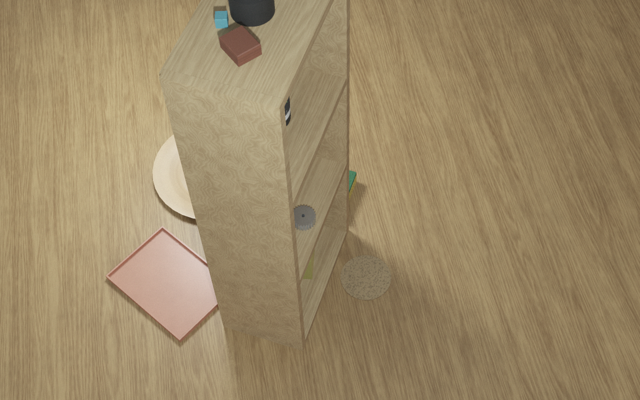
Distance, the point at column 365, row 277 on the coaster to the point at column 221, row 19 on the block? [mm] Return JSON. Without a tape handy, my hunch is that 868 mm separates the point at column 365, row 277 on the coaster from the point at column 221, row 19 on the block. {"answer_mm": 755}
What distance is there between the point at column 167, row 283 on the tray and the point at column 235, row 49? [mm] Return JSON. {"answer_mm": 766}
